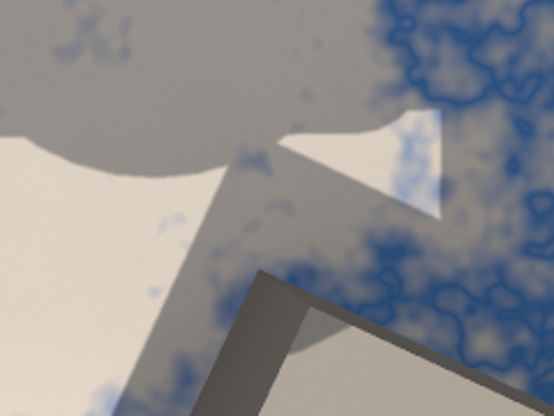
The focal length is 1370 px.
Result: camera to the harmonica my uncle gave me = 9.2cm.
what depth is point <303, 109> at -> I'd estimate 19.2cm.
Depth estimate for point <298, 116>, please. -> 19.2cm from the camera.
